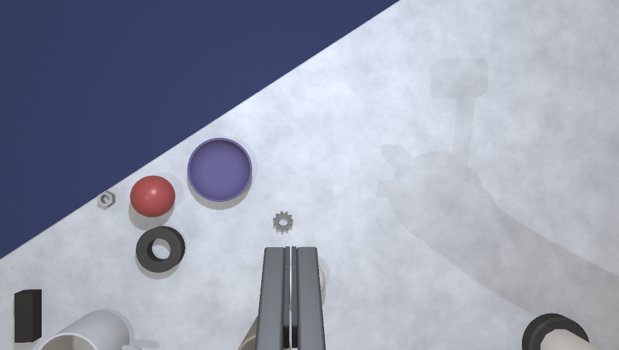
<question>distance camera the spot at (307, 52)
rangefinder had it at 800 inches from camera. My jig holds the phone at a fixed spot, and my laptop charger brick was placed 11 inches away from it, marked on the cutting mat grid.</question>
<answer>About 51 inches, going by the photo. Is 800 inches a typo?</answer>
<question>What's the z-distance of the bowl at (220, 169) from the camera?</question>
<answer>22 inches</answer>
